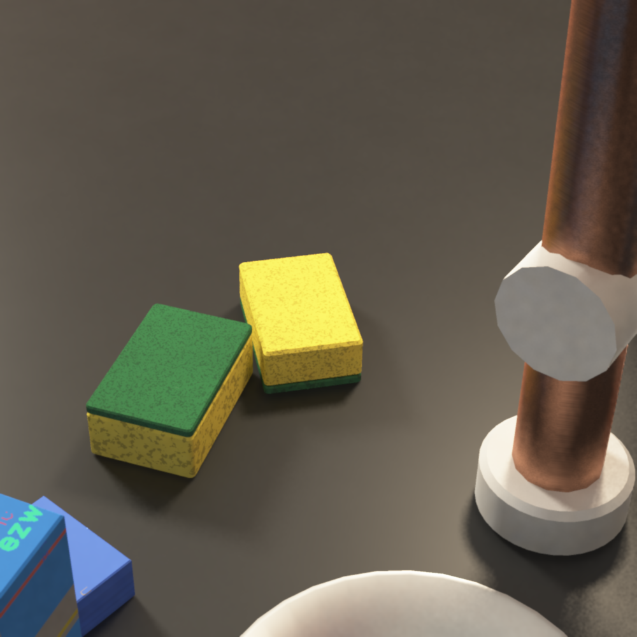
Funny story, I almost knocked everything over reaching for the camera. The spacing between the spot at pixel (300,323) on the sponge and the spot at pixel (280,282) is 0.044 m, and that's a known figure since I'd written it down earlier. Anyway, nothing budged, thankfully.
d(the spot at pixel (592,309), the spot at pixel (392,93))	0.534 m.
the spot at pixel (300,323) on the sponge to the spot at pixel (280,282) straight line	0.044 m.
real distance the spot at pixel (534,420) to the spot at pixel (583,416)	0.028 m.
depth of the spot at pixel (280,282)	0.909 m.
